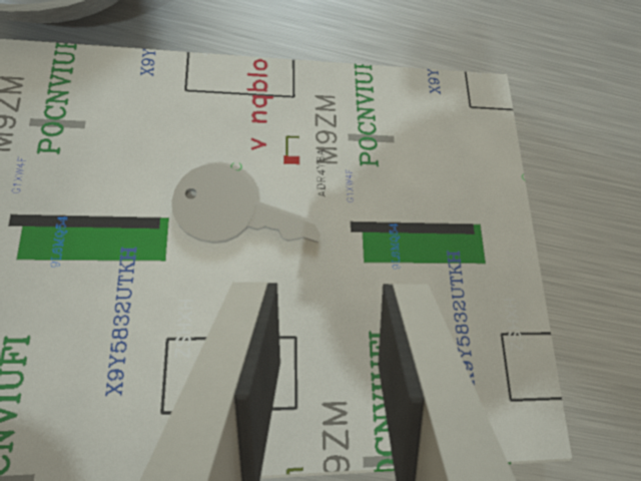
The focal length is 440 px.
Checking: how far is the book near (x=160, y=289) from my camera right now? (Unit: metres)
Approx. 0.142 metres.
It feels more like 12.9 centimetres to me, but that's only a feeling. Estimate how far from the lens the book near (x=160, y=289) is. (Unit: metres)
Approx. 0.142 metres.
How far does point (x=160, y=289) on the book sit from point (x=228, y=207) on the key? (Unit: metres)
Approx. 0.035 metres.
